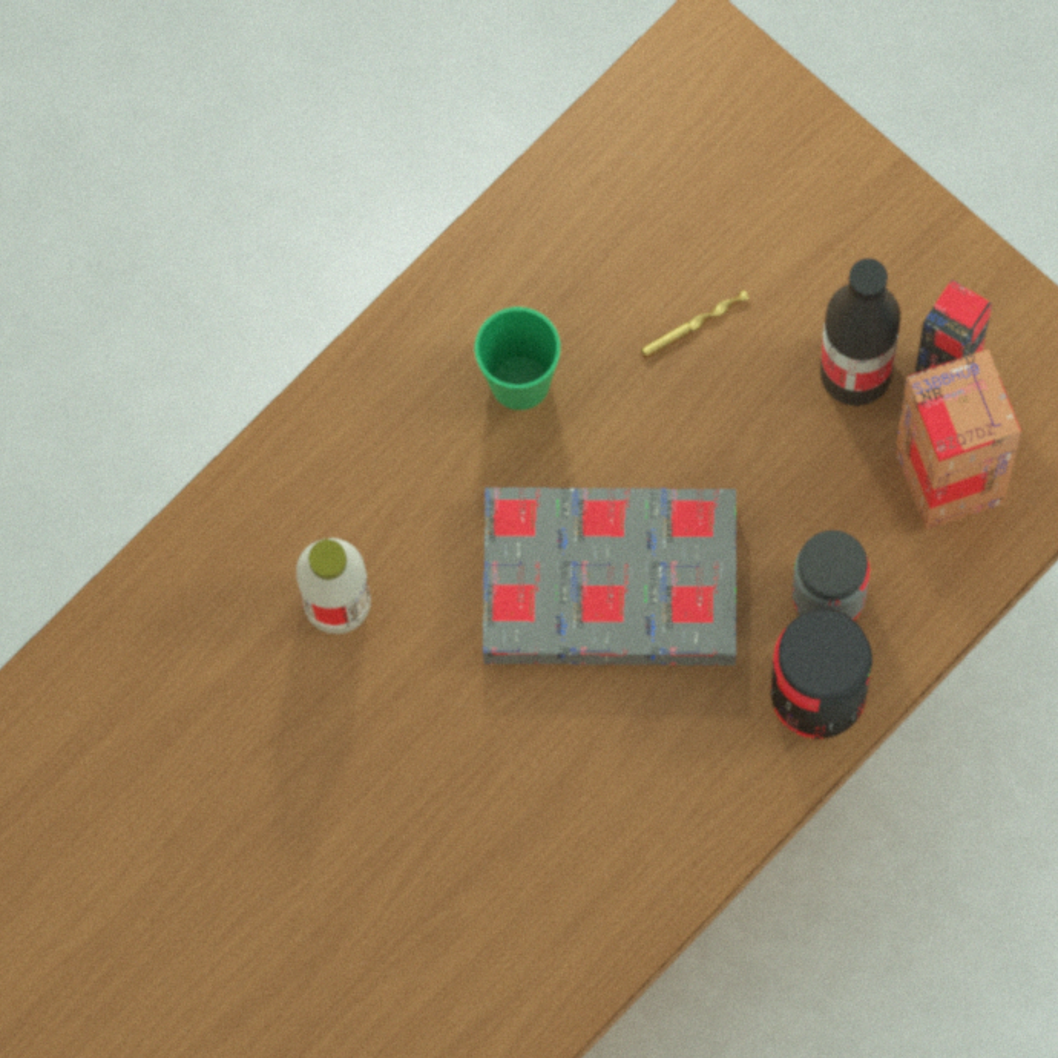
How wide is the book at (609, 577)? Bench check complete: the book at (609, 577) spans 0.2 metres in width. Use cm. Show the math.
Physical size ~ 20.0 cm, as given
So the width is 20.0 cm.
